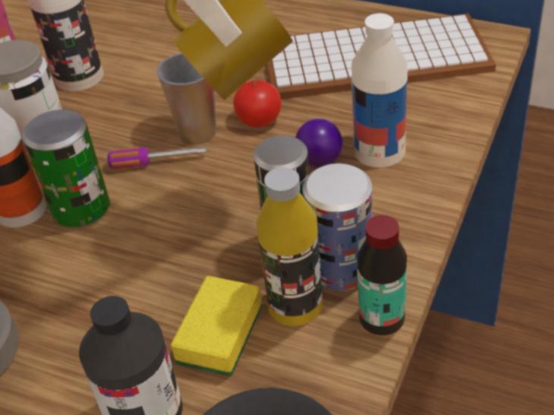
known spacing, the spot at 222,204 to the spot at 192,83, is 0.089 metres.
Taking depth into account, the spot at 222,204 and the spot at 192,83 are 0.089 metres apart.
